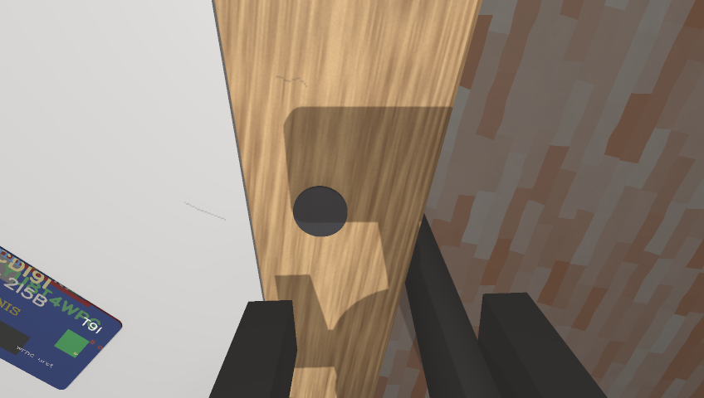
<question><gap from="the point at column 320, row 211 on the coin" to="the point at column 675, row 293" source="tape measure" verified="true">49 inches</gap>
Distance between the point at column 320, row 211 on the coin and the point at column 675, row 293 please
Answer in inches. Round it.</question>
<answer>You said it's 49 inches.</answer>
